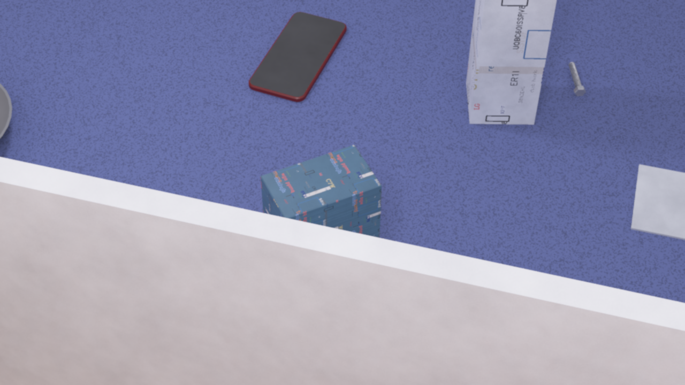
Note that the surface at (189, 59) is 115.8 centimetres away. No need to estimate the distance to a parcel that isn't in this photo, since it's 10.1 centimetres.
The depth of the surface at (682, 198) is 102.6 centimetres.
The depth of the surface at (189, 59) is 115.8 centimetres.
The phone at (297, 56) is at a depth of 115 centimetres.
